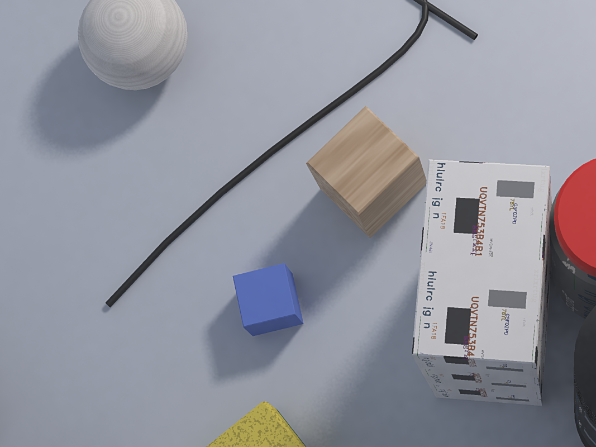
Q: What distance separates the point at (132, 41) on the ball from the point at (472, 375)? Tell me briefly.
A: roughly 11.4 inches
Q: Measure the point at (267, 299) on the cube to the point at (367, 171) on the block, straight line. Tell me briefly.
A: Around 3.8 inches, point to point.
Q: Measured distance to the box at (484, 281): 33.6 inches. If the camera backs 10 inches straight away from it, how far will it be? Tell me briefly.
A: That would be 43.6 inches.
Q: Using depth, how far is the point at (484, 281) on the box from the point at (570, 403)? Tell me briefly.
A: I get 6.5 inches.
